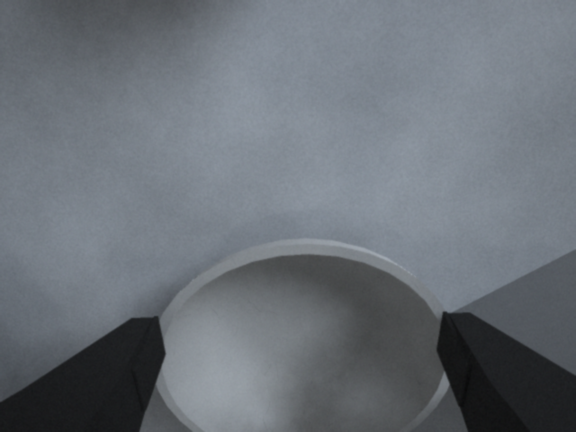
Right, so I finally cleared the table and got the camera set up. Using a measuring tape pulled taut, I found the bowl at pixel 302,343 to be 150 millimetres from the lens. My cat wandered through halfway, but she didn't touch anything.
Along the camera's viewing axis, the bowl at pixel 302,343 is 150 millimetres out.
